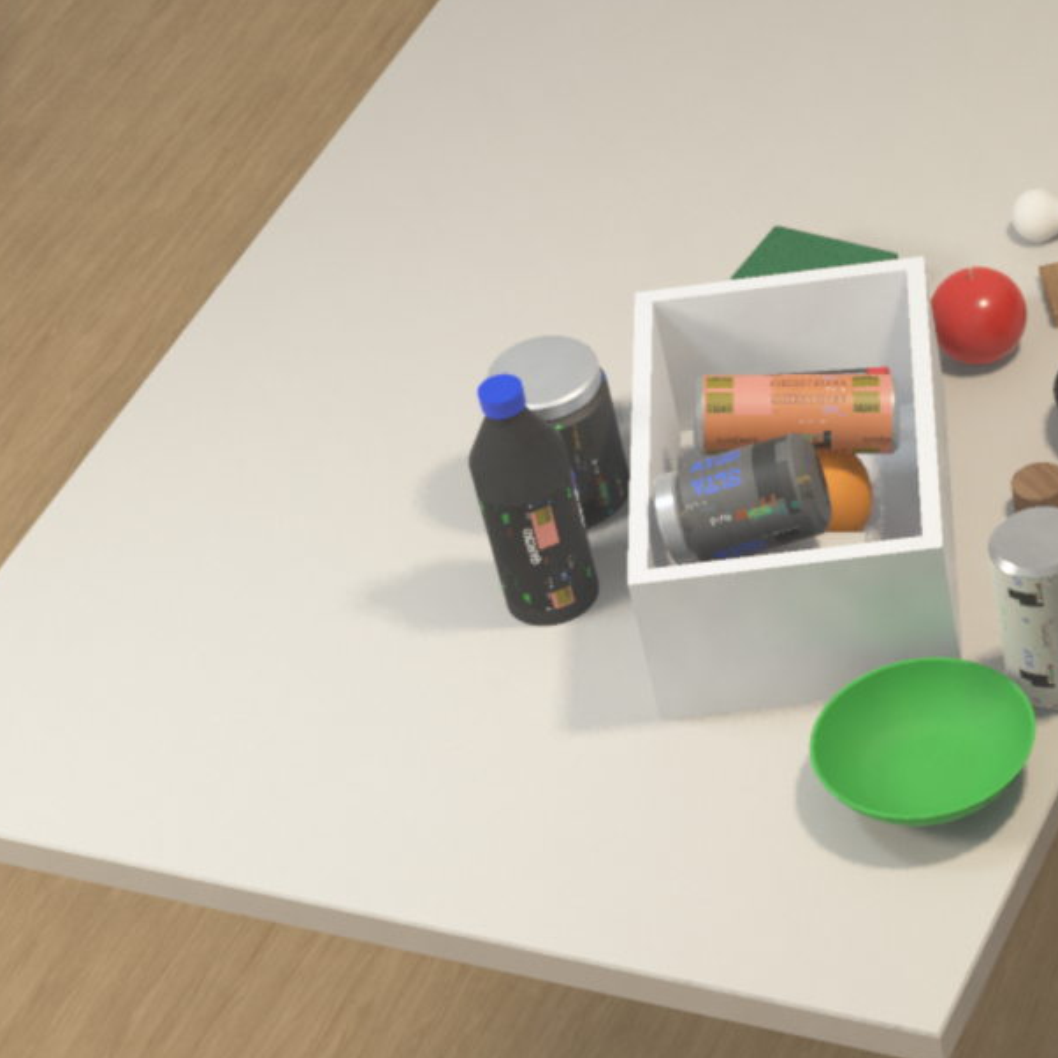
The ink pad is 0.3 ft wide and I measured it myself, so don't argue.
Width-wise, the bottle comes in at 0.2 ft.
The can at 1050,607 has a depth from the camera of 7.7 ft.
